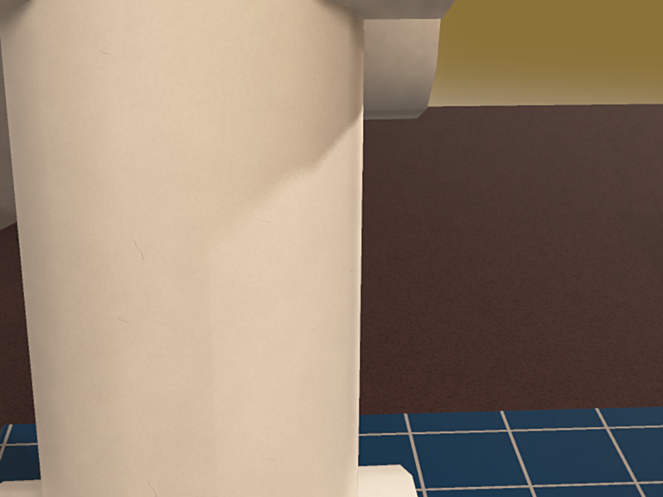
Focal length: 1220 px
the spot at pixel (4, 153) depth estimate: 341.5 cm
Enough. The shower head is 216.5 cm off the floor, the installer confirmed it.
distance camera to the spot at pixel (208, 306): 24.6 cm
